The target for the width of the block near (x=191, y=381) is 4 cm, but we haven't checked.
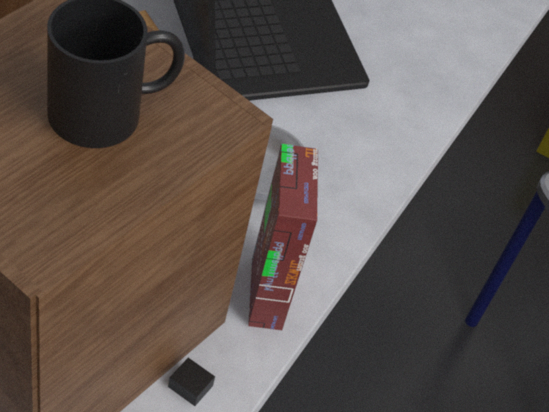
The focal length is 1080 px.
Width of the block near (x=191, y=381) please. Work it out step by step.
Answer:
Depth: about 112.0 cm
Edge pixels: (176, 370), (206, 392)
Apparent size = sqrt((206 - 176)^2 + (392 - 370)^2) = 37 px
Physical size = depth * apparent size / focal length = 112.0 * 37 / 1080 = 3.8 cm
